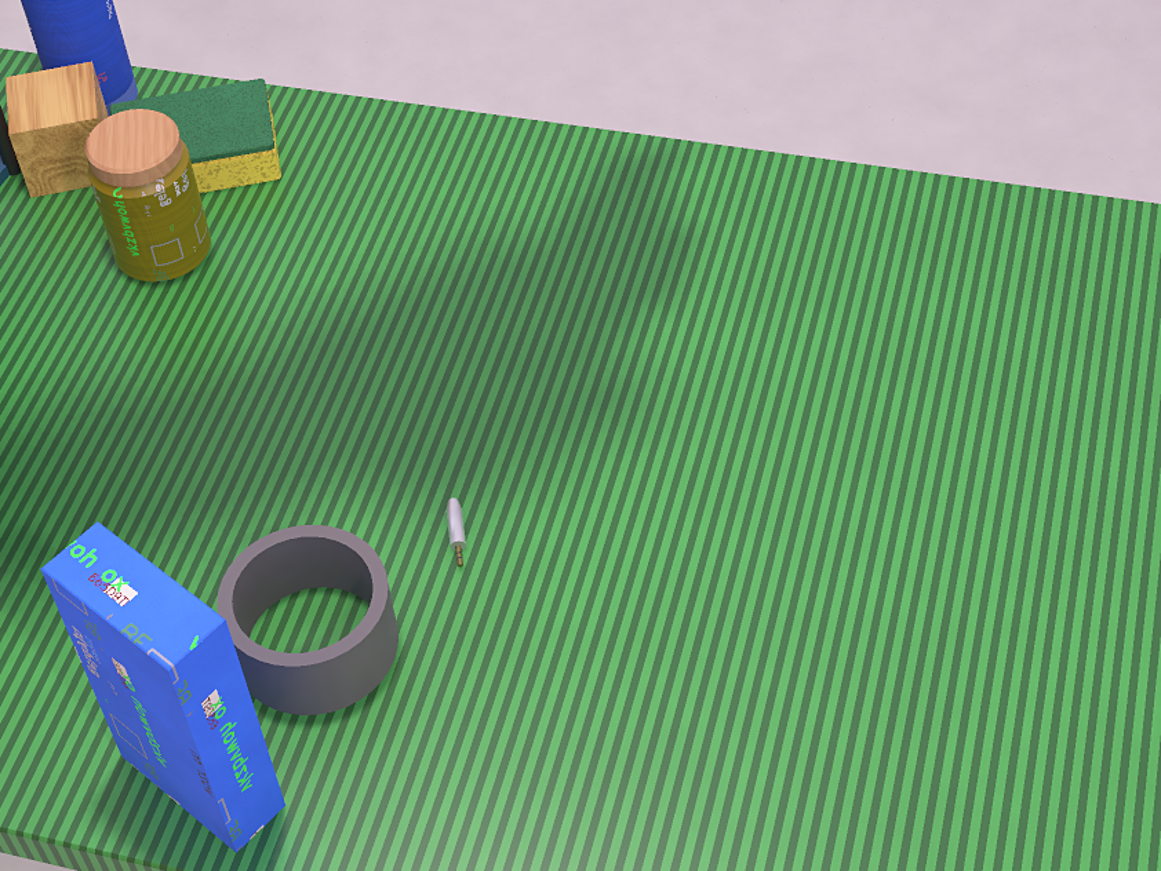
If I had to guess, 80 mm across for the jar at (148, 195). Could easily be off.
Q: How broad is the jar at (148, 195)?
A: Roughly 61 mm
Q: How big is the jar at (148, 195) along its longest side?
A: Roughly 110 mm
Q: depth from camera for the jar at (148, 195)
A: Roughly 1242 mm
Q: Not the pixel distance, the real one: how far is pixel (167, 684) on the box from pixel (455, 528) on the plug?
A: Roughly 267 mm
